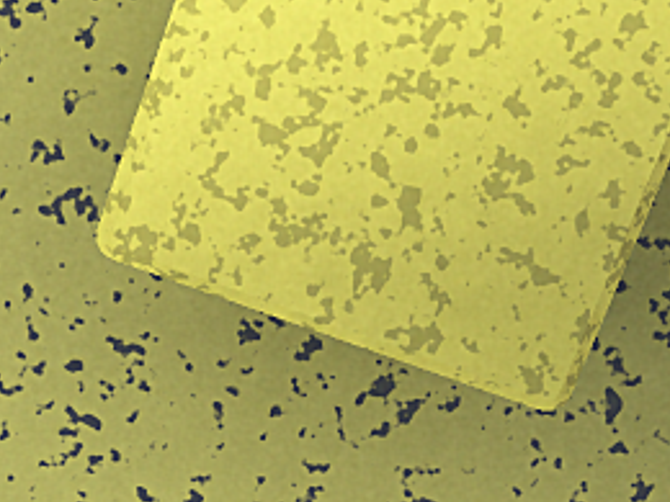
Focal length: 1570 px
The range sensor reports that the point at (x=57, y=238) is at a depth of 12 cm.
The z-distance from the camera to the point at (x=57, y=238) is 12 cm.
